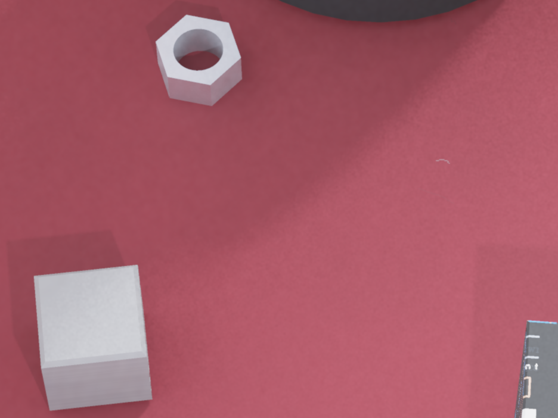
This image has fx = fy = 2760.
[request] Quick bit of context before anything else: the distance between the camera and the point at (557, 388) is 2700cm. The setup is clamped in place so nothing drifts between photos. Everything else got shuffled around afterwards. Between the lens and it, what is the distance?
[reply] 2700cm can't be right. It looks like about 80.6cm.
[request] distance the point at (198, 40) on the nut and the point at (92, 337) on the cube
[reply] Approx. 13.4cm.
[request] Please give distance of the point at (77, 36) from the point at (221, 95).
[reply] Approx. 5.6cm.
